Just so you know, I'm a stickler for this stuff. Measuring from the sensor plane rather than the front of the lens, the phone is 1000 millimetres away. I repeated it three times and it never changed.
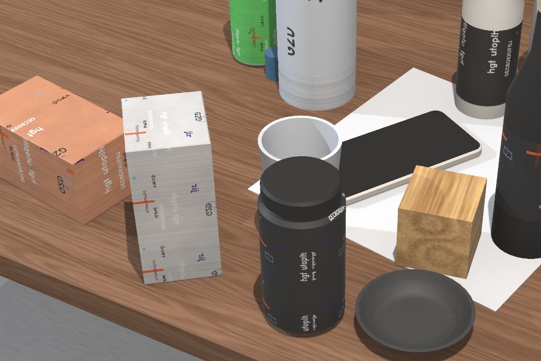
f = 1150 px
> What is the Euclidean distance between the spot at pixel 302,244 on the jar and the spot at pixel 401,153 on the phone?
247 millimetres.
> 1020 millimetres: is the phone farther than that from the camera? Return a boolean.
False
